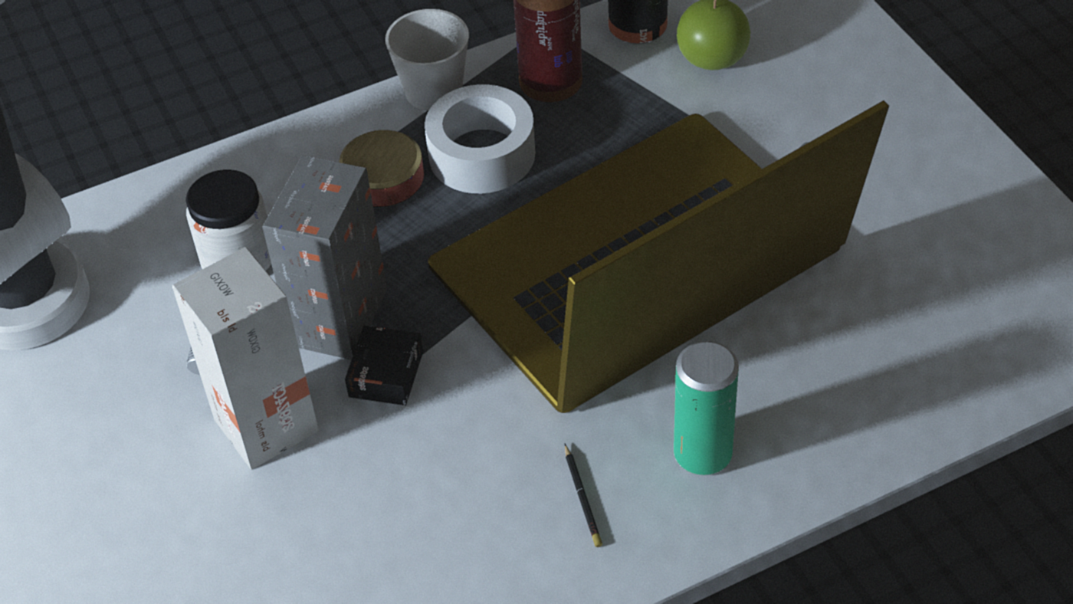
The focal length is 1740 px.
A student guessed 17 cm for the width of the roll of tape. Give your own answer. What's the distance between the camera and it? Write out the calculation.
Physical span ≈ 10.9 cm
Edge pixels: (427, 143), (533, 134)
Span in pixels = √((533 − 427)² + (143 − 134)²) = 106 px
Depth = focal length × physical span / span in pixels = 1740 × 10.9 / 106 = 178.9 cm
